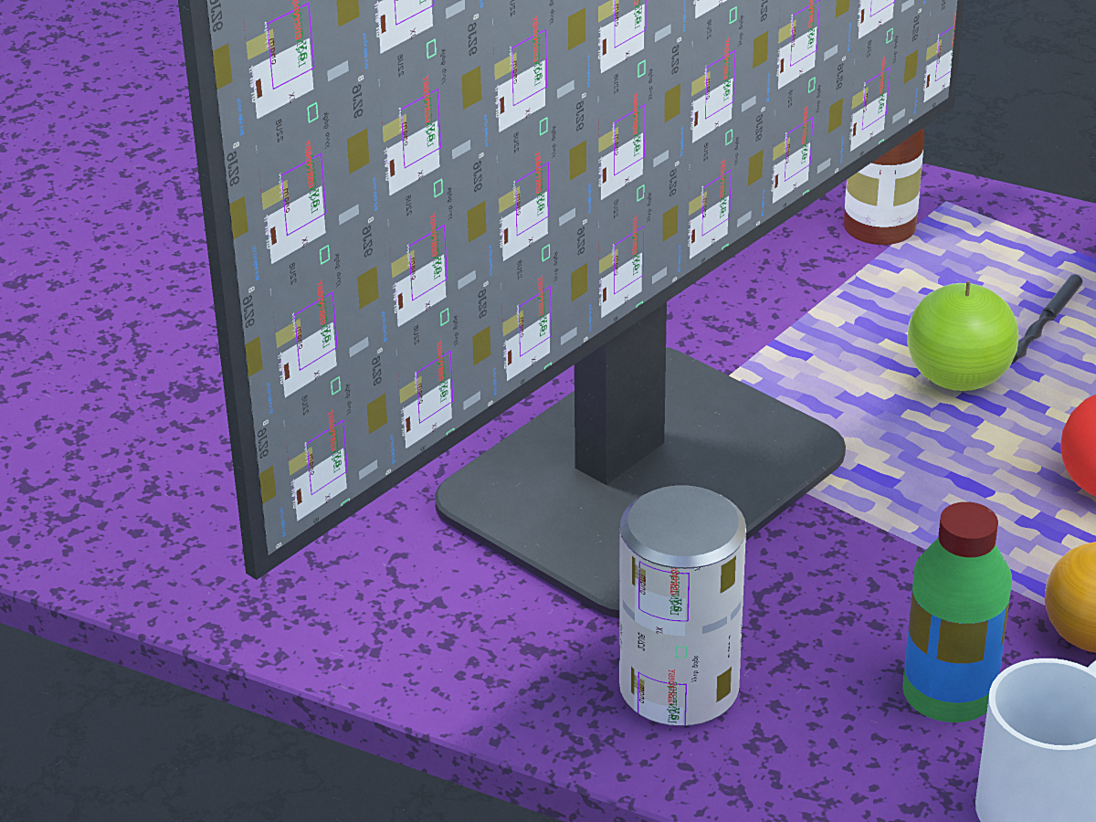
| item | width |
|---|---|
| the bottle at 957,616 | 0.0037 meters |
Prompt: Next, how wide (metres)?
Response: I think there's been a mix-up: it looks like 0.05 meters, not 0.0037 meters.

